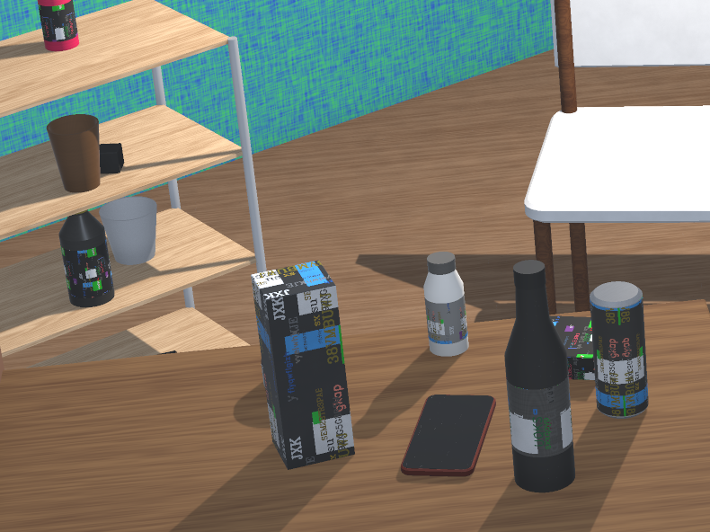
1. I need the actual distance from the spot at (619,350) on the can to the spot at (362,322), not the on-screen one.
~235 cm
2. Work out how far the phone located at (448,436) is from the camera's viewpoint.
~264 cm
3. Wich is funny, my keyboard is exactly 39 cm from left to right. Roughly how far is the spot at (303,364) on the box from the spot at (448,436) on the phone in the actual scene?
~17 cm
